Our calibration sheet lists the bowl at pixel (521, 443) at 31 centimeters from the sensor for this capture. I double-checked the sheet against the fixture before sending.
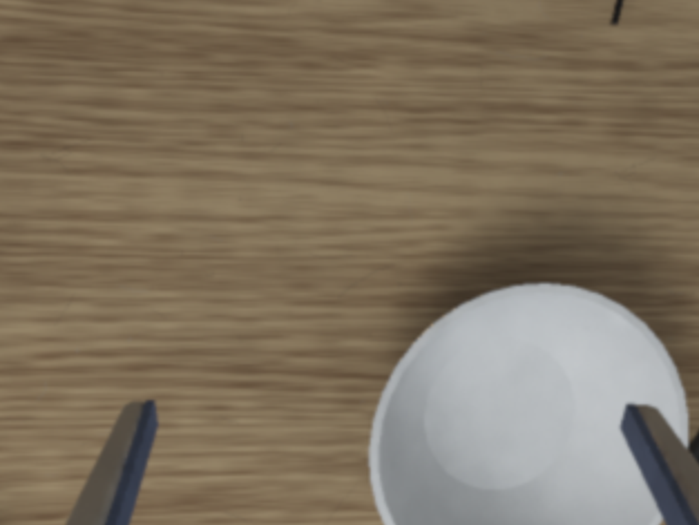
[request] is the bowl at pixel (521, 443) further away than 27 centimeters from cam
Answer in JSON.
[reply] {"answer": true}
